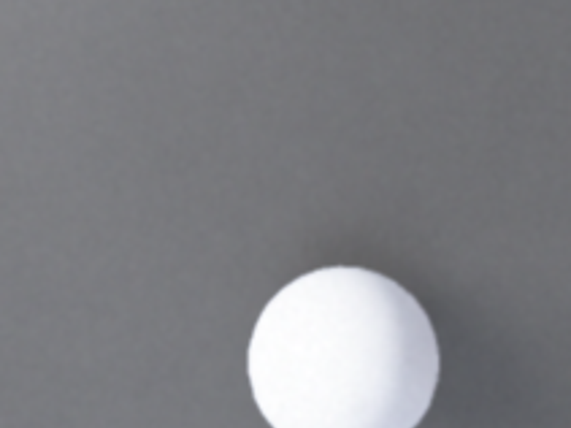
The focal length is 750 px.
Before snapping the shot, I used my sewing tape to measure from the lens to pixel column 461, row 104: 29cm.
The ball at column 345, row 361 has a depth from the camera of 24.7cm.
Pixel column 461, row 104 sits 29cm from the camera.
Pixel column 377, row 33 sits 28.7cm from the camera.
